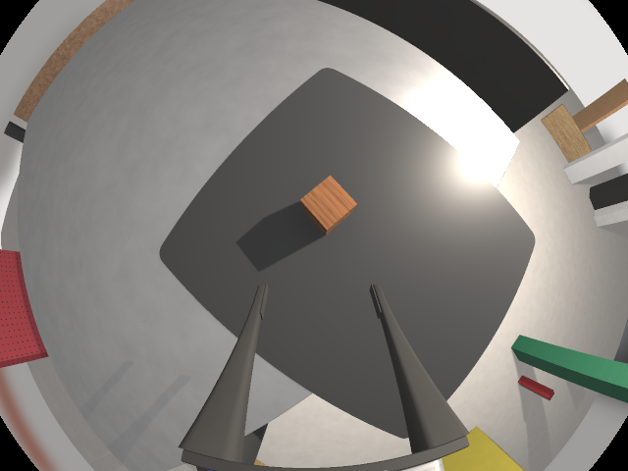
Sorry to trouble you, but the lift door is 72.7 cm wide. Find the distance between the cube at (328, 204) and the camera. 21.9 cm.
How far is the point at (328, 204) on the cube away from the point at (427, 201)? 13.5 cm.
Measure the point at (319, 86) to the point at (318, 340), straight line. 34.3 cm.
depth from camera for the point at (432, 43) 35.5 cm.
